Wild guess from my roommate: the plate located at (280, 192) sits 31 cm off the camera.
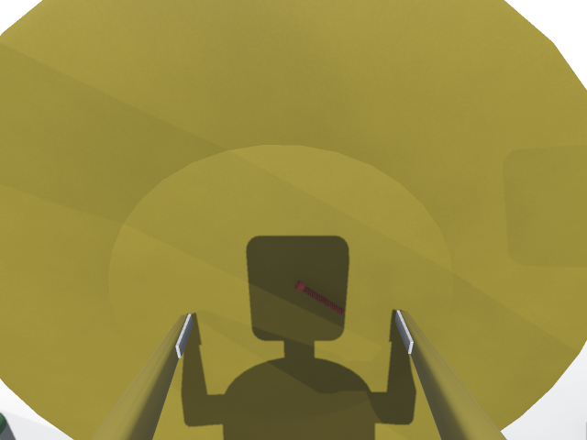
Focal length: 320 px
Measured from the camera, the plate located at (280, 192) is 12 cm away.
